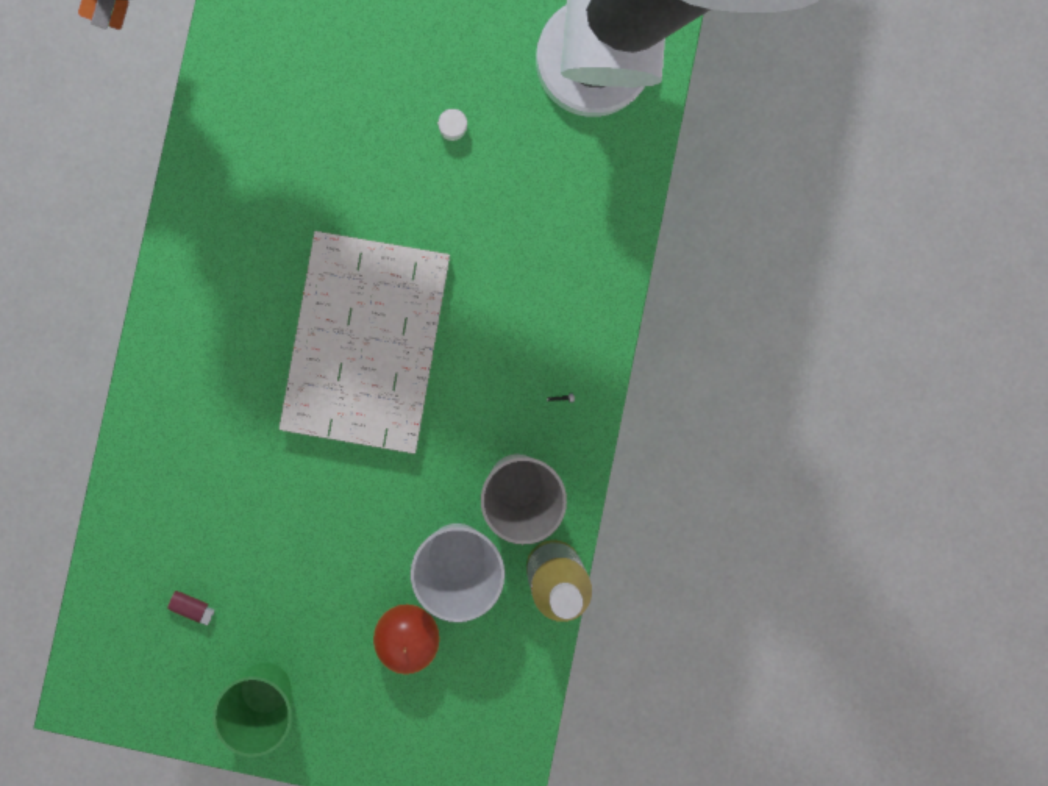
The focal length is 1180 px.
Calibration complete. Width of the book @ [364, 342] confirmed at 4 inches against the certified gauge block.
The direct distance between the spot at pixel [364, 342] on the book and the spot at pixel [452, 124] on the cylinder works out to 7 inches.
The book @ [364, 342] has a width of 4 inches.
